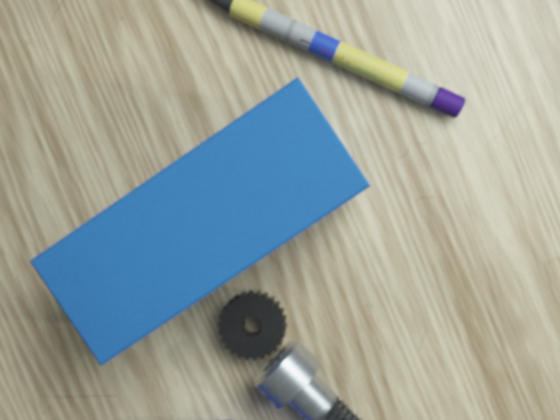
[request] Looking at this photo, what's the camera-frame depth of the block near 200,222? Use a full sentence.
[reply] Relative to the camera, the block near 200,222 sits at a depth of 23.5 centimetres.
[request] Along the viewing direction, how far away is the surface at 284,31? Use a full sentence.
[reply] Measured from the camera, the surface at 284,31 is 29.9 centimetres away.
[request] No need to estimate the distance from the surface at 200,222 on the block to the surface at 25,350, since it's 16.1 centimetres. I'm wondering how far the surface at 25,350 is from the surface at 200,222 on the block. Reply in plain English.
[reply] Straight-line distance, the surface at 200,222 on the block to the surface at 25,350: 16.1 centimetres.
